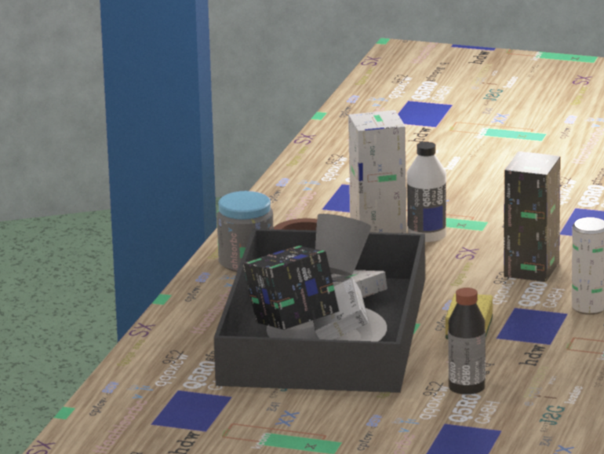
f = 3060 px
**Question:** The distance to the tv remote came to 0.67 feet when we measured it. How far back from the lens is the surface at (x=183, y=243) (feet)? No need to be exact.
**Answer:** approximately 19 feet

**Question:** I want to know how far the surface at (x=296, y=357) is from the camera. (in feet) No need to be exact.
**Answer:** approximately 14 feet

